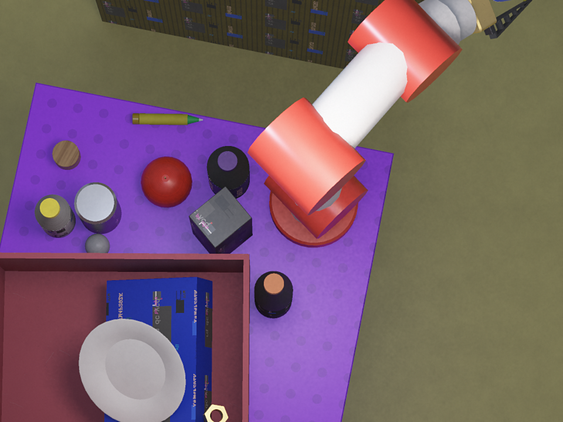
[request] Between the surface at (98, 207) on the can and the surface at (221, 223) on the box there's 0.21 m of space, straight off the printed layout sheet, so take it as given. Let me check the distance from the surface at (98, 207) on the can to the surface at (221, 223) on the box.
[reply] The straight-line distance between the surface at (98, 207) on the can and the surface at (221, 223) on the box is 0.21 m.
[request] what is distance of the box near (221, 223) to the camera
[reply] In camera coordinates, the box near (221, 223) has a depth of 3.25 m.
